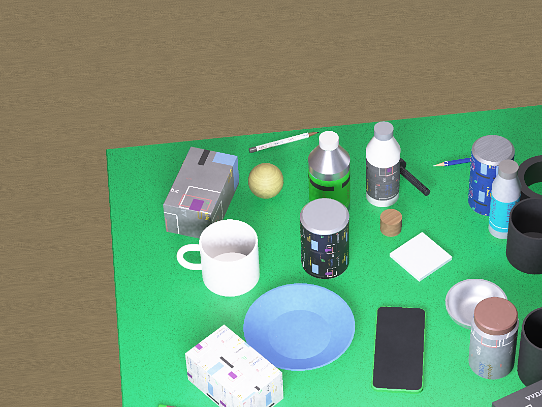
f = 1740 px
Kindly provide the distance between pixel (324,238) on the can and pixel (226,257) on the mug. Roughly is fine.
The distance is about 0.2 metres.
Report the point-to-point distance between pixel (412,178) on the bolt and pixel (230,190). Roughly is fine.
I'd say 0.3 metres.
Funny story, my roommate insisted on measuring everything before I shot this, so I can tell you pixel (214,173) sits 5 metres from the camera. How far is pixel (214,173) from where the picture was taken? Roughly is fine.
According to the information above, 5 metres.
